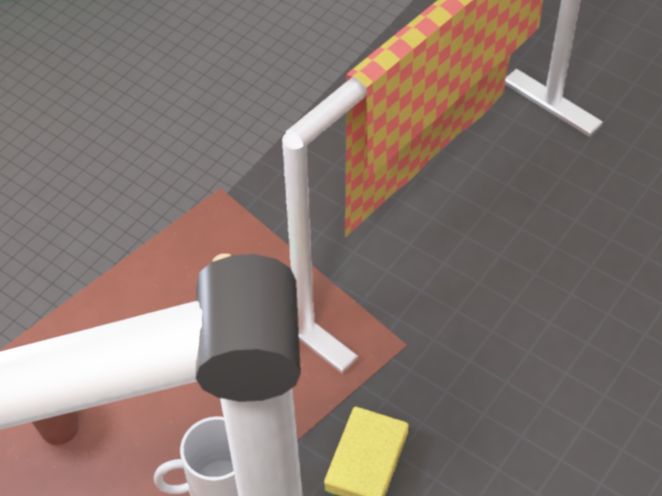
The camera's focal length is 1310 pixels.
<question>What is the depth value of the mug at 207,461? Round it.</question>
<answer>1.6 meters</answer>
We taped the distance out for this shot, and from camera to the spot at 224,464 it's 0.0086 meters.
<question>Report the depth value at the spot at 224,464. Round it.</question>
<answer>0.0086 meters can't be right. It looks like about 1.6 meters.</answer>
